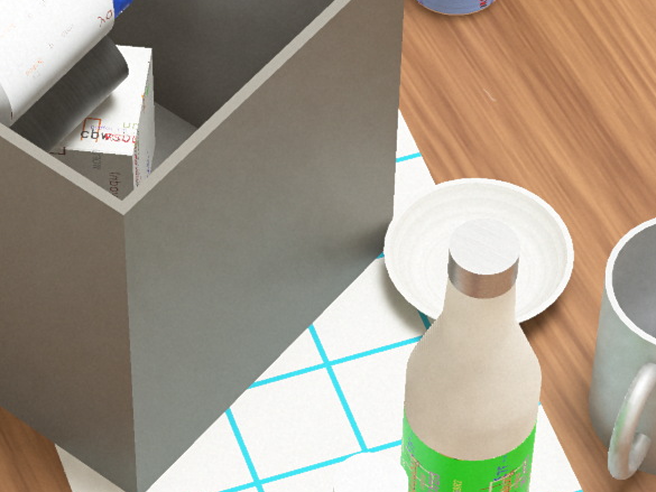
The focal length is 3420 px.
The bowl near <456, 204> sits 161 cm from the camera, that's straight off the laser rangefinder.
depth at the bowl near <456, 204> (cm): 161
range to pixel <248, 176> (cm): 144
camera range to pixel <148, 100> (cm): 159
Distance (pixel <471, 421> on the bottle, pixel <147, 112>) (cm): 28
